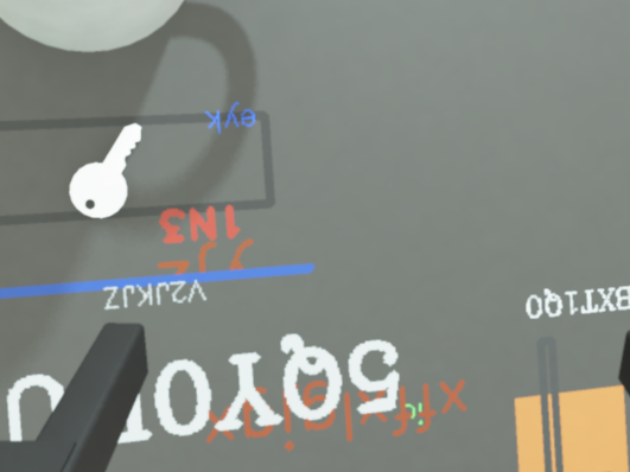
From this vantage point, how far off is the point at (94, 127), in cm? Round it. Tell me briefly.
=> 28 cm, roughly.
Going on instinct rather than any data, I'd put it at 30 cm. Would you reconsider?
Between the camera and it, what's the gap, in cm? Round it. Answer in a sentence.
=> That's 28 cm.
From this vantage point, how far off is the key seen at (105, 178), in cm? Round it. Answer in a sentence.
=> That's 28 cm.
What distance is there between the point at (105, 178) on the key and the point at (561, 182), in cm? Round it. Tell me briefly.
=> Straight line: 19 cm.
